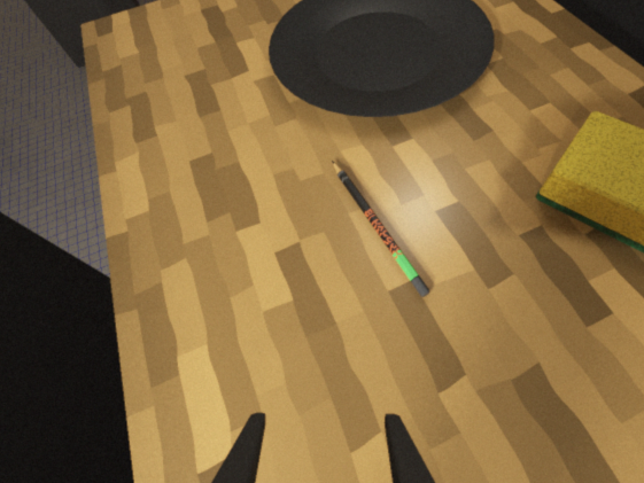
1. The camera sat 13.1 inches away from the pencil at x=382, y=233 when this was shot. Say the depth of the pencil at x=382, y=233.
13.1 inches, going by the figure you gave.
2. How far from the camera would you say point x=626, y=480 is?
It's 9.3 inches away.
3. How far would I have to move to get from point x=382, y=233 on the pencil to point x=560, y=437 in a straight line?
It comes to 7.8 inches.
